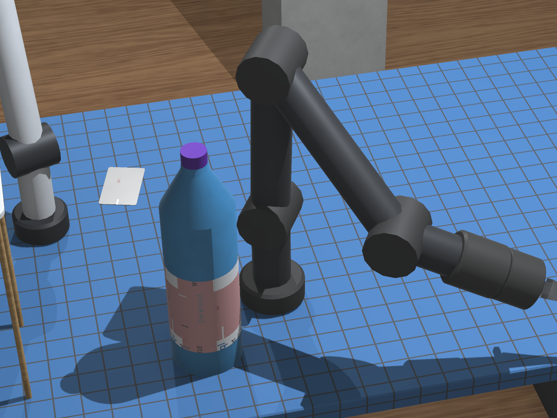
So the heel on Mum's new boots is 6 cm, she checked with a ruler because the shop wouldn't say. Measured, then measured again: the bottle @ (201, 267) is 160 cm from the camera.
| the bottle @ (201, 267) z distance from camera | 160 cm |
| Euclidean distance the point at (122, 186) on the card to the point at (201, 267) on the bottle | 44 cm |
